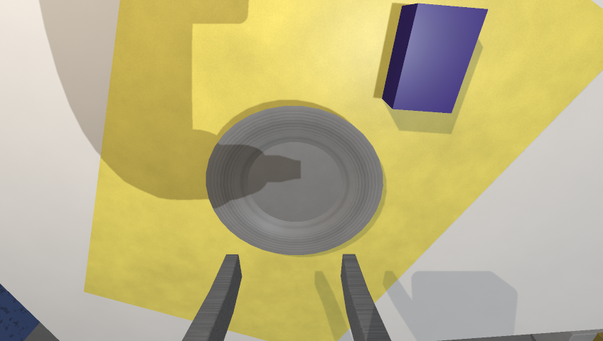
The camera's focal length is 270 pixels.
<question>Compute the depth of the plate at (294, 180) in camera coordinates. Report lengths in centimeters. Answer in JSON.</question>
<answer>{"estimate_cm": 22.6}</answer>
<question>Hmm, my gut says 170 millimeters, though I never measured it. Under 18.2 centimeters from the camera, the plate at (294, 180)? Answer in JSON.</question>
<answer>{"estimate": false}</answer>
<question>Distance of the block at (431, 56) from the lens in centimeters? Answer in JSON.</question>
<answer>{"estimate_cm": 15.7}</answer>
